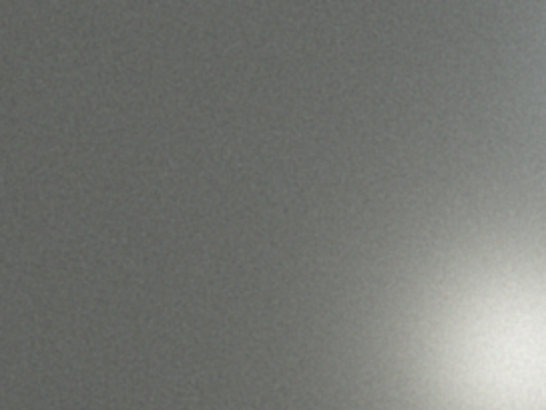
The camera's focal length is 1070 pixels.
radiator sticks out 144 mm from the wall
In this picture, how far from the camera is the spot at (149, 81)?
approximately 281 mm

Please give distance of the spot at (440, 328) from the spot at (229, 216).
approximately 59 mm

